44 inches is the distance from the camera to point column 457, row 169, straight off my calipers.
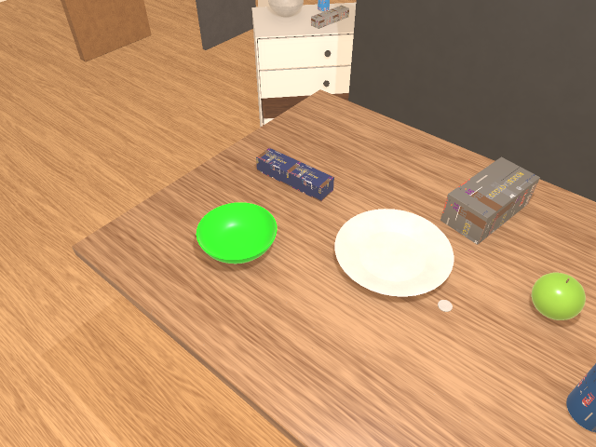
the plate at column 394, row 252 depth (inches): 36.6
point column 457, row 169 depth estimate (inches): 44
